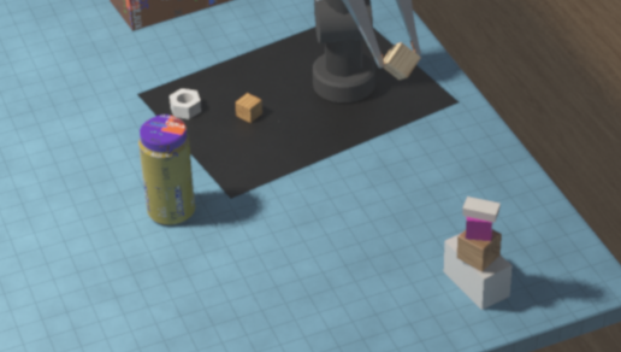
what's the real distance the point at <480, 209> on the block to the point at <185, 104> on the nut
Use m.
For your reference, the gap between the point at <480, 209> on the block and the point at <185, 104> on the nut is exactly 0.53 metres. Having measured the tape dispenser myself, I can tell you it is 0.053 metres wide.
0.53 metres, as you mentioned.
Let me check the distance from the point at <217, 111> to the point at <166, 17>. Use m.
It comes to 0.24 metres.
